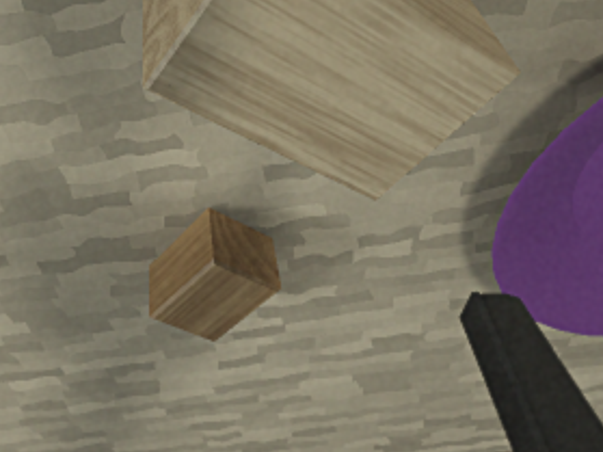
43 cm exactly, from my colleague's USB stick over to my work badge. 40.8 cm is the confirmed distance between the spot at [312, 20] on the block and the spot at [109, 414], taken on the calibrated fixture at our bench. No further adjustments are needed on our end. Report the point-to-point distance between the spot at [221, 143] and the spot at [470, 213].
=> 15.4 cm
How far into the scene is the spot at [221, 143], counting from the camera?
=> 33.8 cm
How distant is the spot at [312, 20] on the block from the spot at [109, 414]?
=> 40.8 cm
